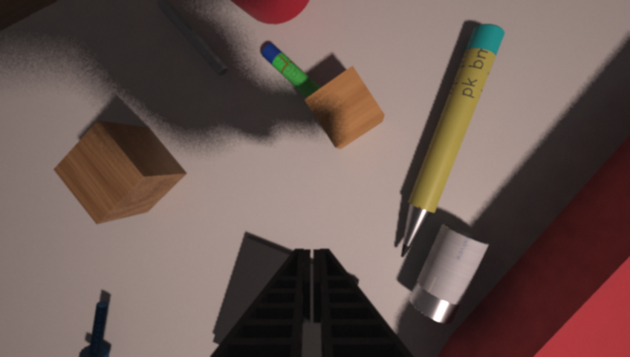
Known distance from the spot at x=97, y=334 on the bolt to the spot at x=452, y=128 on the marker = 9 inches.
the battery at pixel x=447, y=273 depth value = 6 inches
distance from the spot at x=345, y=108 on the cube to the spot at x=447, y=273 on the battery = 3 inches
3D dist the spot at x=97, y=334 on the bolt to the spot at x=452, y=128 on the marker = 9 inches
